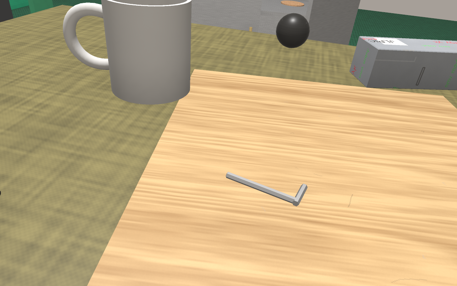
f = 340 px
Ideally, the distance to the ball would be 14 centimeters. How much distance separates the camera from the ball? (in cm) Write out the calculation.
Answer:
Real size ≈ 4.1 cm
Edges: (276, 30), (309, 30)
Apparent size = 309 - 276 = 33 px
Distance = focal length · real size / apparent size = 340 · 4.1 / 33 = 42.2 cm
